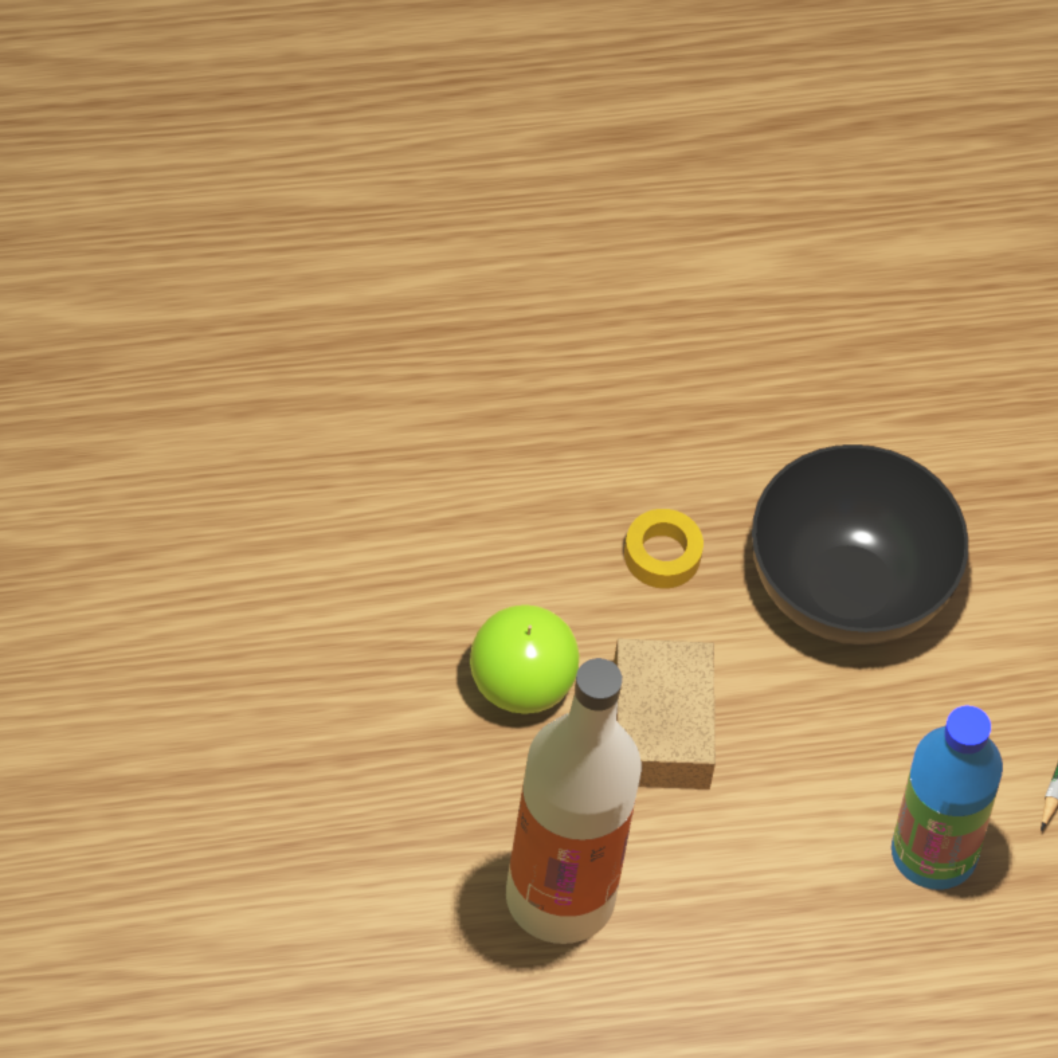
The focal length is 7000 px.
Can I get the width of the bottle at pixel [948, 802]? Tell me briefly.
I'd estimate 0.06 metres.
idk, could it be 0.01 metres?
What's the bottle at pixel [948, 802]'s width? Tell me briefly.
That'd be about 0.06 metres.
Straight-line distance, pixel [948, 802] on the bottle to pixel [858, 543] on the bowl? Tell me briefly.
roughly 0.3 metres
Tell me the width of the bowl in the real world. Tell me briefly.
0.15 metres
